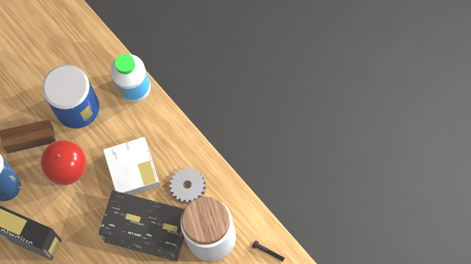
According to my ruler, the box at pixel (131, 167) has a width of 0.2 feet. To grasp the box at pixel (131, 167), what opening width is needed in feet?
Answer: 0.2 feet
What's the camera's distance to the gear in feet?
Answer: 6.1 feet
